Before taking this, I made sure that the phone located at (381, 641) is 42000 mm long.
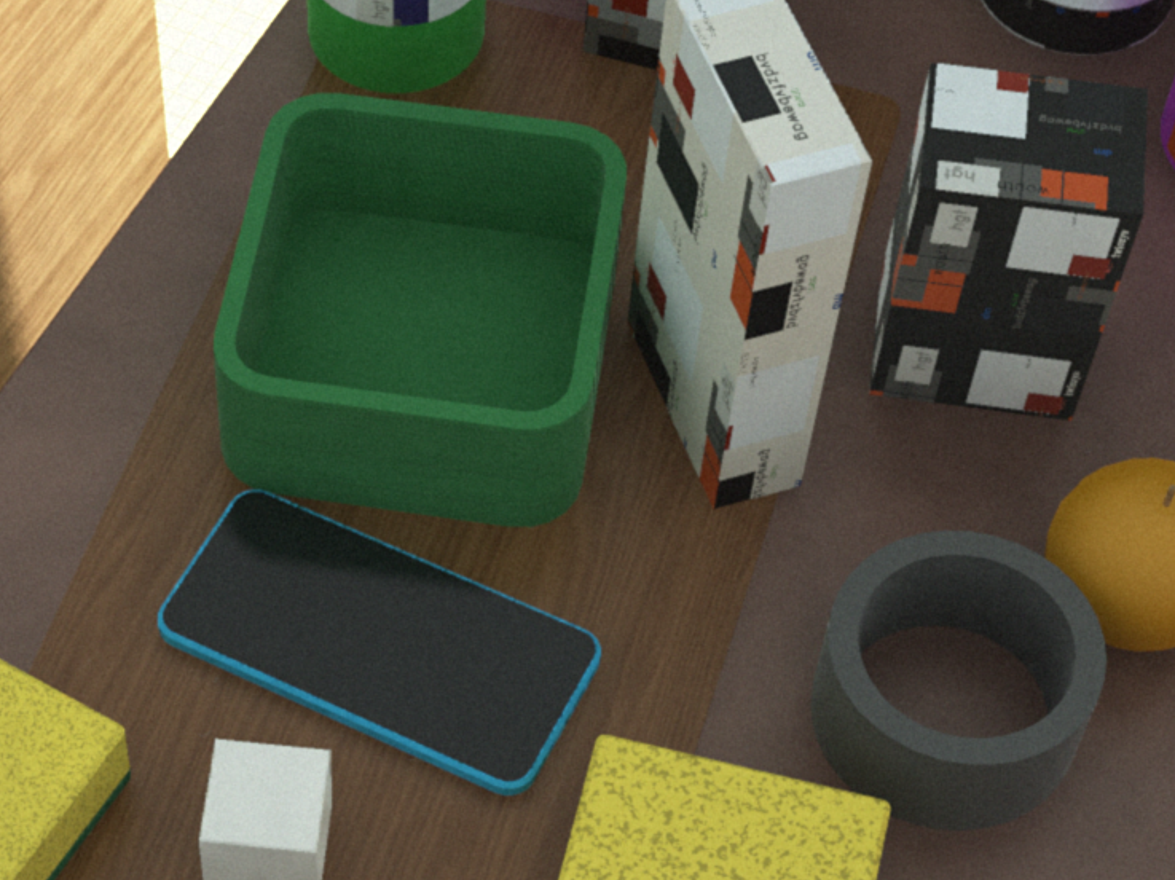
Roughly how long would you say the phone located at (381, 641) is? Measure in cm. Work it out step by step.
42000 mm can't be right, so I'll go by the picture.
Distance: about 105.6 cm
Edge pixels: (197, 555), (567, 723)
Size in the image = sqrt((567 - 197)^2 + (723 - 555)^2) = 406 px
Focal length: about 2860 px
Physical size = distance * size in the image / focal length = 105.6 * 406 / 2860 = 15.0 cm
